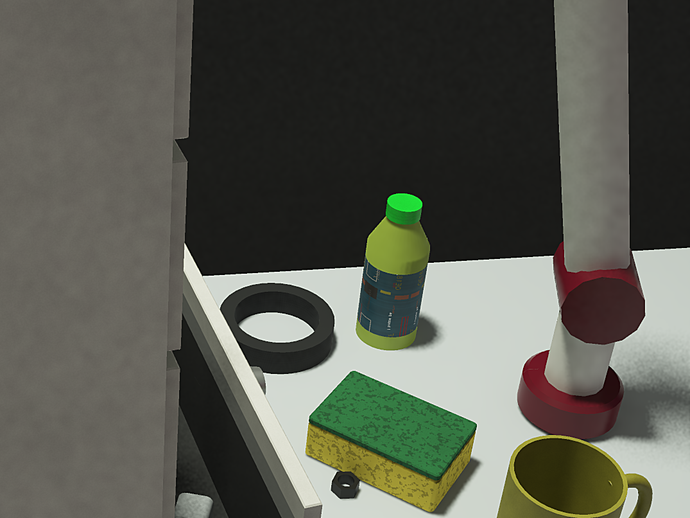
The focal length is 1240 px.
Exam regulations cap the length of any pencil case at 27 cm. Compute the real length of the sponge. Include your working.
Depth ≈ 97.1 cm
Opposite edges: (319, 405), (460, 471)
Apparent size = √((460 − 319)² + (471 − 405)²) = 156 px
Actual size = depth × apparent size / focal length = 97.1 × 156 / 1240 = 12.2 cm
